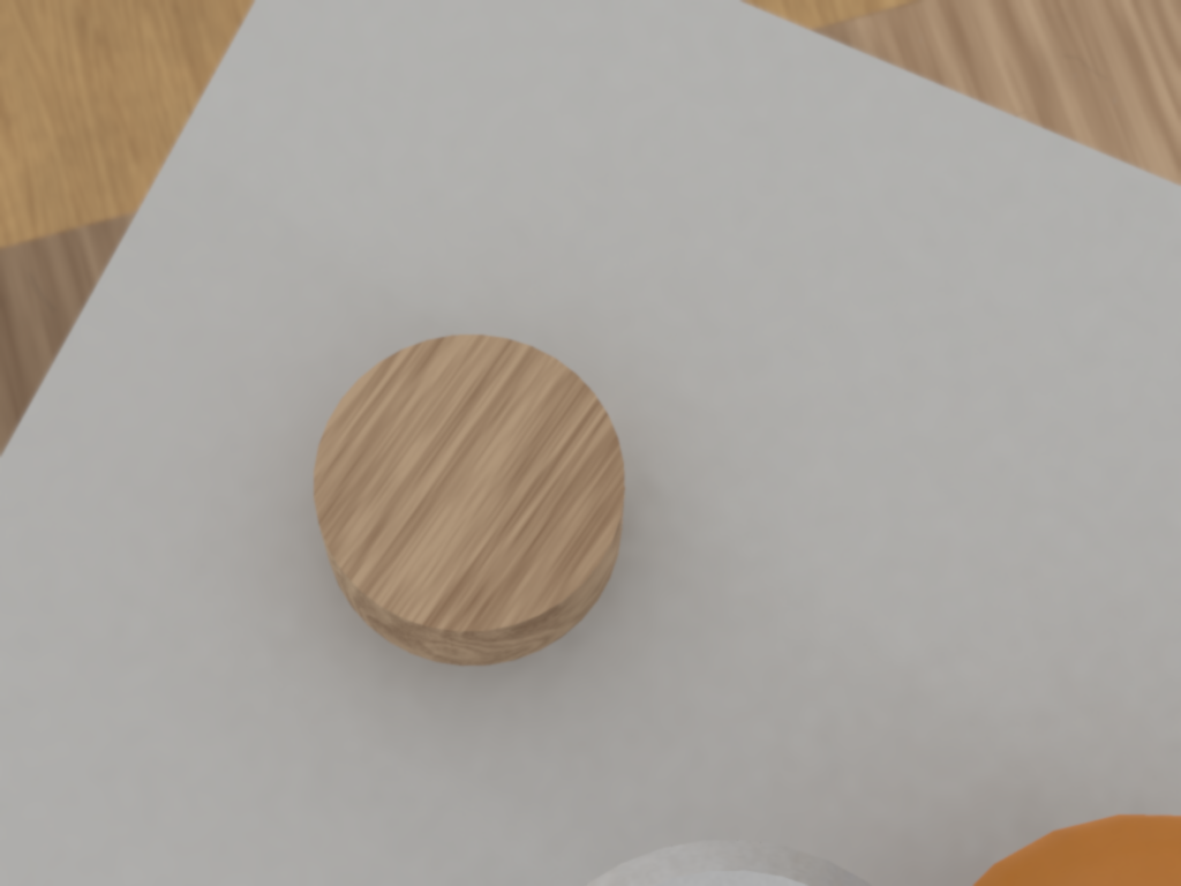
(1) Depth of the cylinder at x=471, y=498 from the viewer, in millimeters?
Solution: about 434 mm
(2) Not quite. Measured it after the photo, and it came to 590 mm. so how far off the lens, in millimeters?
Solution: 590 mm
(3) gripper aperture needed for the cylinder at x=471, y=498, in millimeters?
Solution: about 64 mm
